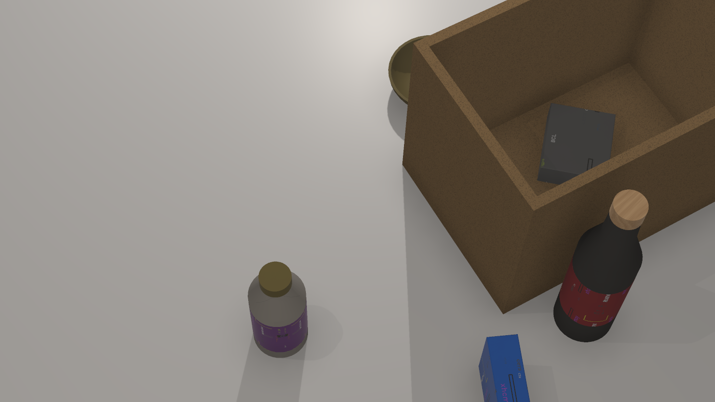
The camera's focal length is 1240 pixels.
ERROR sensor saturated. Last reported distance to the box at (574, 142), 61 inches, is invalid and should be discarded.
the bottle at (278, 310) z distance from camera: 44.6 inches
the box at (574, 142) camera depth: 51.4 inches
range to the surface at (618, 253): 42.8 inches
